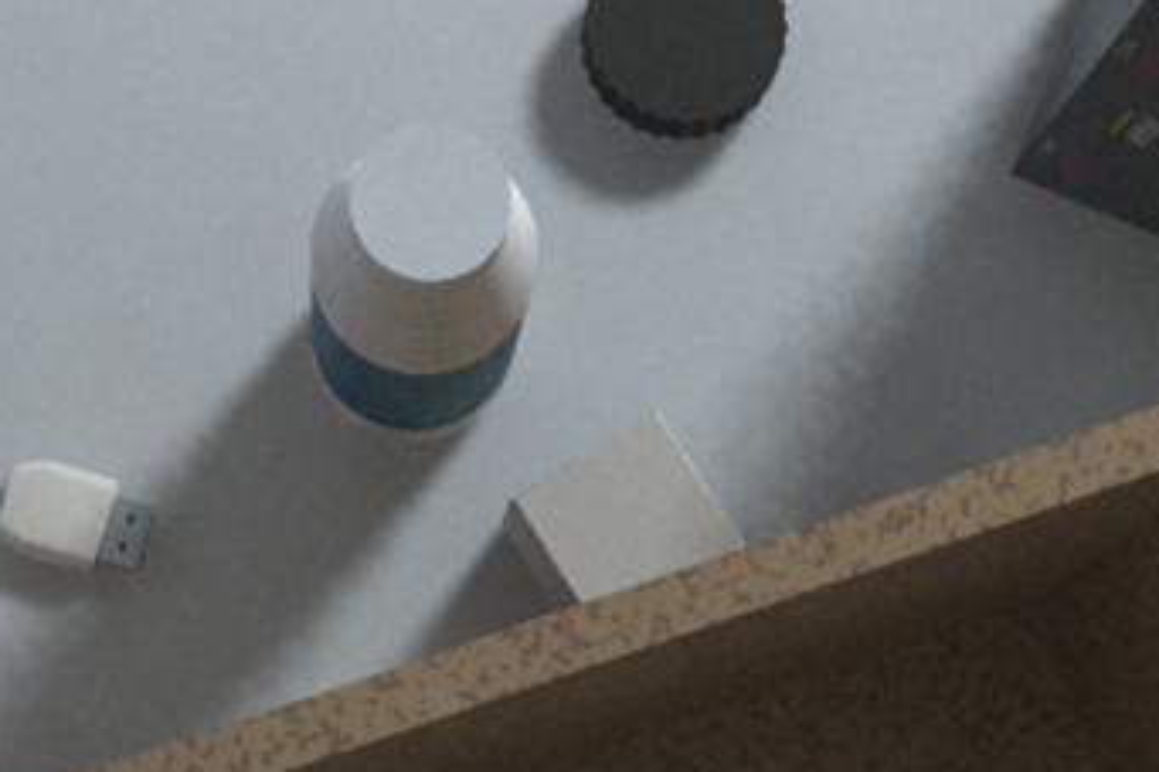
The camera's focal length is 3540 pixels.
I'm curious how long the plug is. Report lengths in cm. 3.1 centimetres
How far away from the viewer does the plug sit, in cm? 76.1 centimetres
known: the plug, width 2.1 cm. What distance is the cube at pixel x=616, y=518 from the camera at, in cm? 78.7 centimetres
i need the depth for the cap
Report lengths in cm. 84 centimetres
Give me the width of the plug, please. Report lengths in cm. 2.1 centimetres
